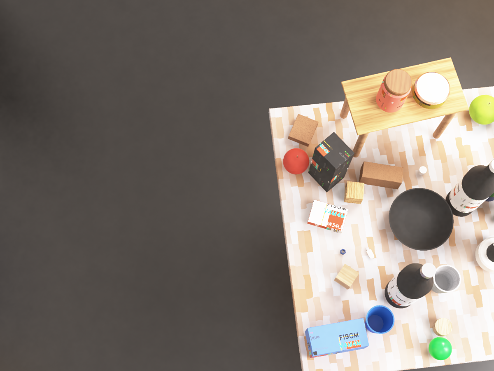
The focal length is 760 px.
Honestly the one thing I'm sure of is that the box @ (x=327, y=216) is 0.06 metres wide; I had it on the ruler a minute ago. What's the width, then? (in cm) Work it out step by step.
Real span = 6.0 cm (your figure)
There's nothing to calculate: the width is 6.0 cm.
